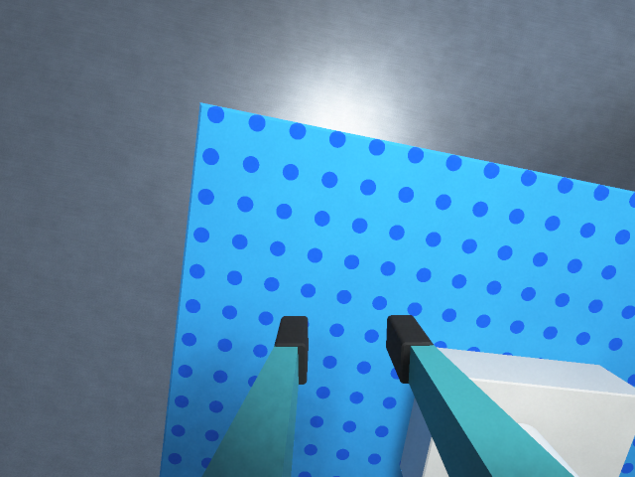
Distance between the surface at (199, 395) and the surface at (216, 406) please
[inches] 0.6
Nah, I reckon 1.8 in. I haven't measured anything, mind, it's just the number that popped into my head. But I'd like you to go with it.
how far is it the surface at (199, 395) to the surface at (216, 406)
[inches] 0.6
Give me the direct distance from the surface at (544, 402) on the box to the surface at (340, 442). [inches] 5.1
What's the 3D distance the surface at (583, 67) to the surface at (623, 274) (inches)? 34.9
